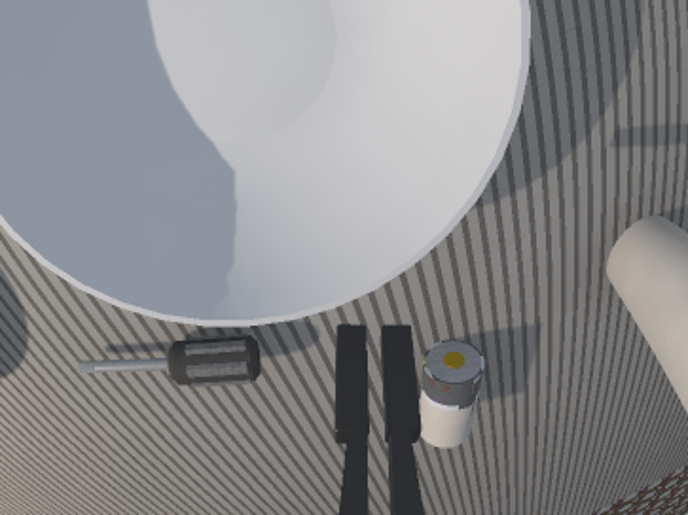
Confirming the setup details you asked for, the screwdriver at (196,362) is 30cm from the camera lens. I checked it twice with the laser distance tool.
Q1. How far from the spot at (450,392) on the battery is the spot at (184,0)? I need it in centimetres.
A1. 29cm.

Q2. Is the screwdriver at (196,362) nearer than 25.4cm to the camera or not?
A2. No.

